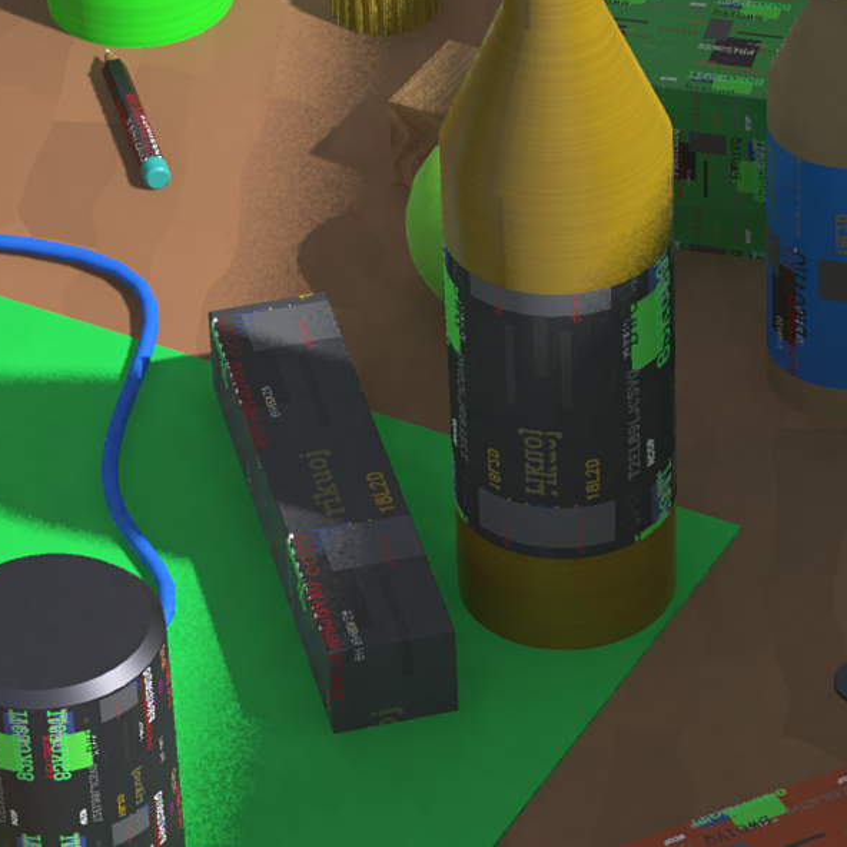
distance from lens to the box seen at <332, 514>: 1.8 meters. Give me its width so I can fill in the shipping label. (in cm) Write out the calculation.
Depth = 180.0 cm (from the question)
Opposite edges: (265, 534), (399, 488)
Size in the image = sqrt((399 - 265)**2 + (534 - 488)**2) = 142 px
Focal length ~ 5050 px
Real size = depth * size in the image / focal length = 180.0 * 142 / 5050 = 5.1 cm
